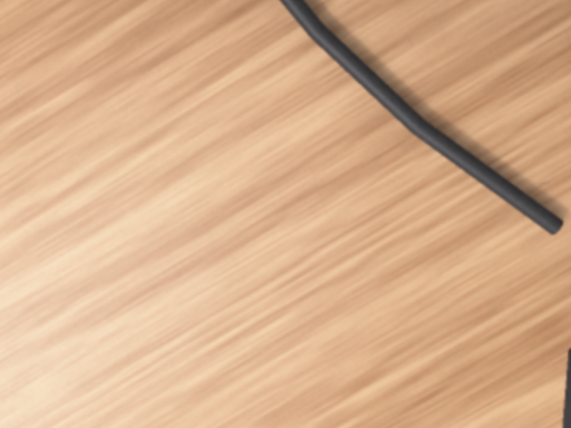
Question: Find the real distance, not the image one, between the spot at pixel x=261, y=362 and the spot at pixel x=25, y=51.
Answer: Close to 108 mm.

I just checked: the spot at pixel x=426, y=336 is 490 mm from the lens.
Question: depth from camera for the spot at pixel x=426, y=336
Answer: Depth: 490 mm.

